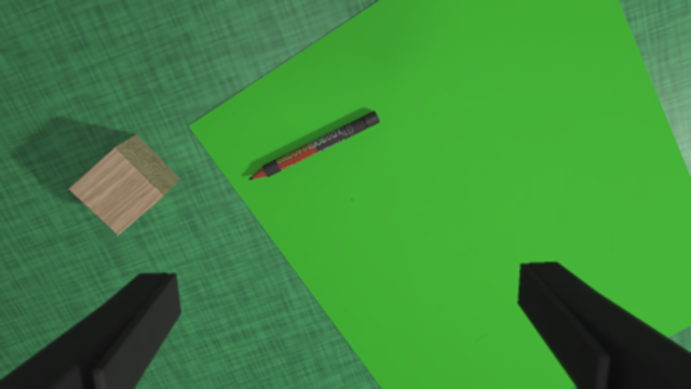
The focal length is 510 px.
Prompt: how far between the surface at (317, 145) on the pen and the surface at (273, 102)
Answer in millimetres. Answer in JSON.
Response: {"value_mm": 49}

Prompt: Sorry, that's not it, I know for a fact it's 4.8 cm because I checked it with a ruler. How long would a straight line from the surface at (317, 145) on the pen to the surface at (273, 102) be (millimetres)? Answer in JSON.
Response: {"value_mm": 48}

